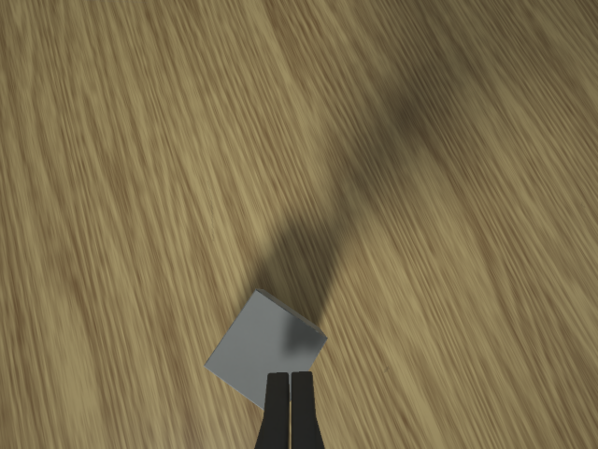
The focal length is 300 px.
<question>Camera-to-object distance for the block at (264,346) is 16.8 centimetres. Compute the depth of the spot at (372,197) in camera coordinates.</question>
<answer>Approximately 24.3 centimetres.</answer>
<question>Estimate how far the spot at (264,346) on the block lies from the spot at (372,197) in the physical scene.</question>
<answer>Approximately 14.2 centimetres.</answer>
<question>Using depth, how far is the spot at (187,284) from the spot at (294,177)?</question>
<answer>Approximately 11.9 centimetres.</answer>
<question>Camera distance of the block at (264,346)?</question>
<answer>16.8 centimetres.</answer>
